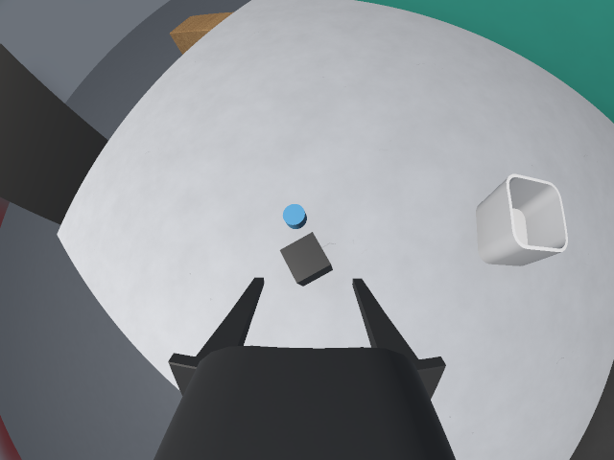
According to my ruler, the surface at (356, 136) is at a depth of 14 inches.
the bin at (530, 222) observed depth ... 10.4 inches
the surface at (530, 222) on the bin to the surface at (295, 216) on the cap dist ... 12.9 inches
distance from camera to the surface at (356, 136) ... 14 inches
